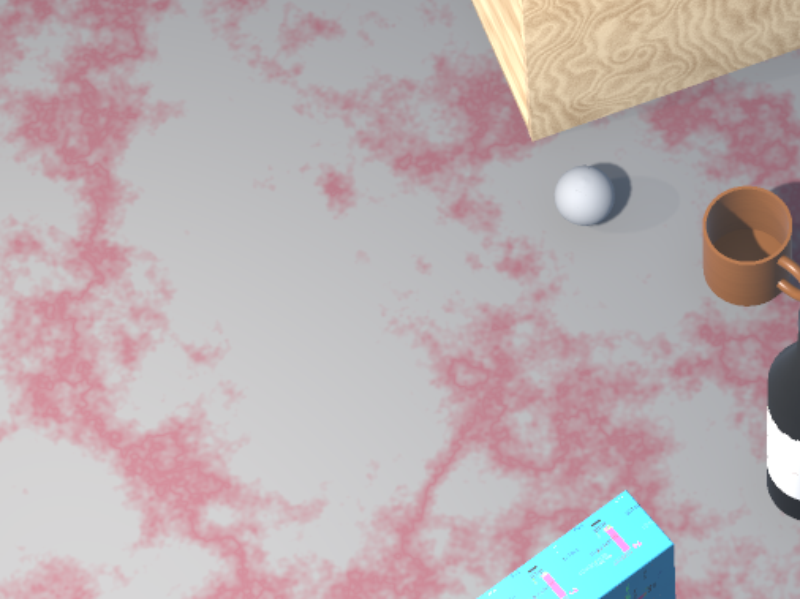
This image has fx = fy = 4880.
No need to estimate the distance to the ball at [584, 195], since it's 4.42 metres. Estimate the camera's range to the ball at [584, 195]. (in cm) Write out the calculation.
Depth = 442.0 cm (your figure)
Answer: 442.0 cm
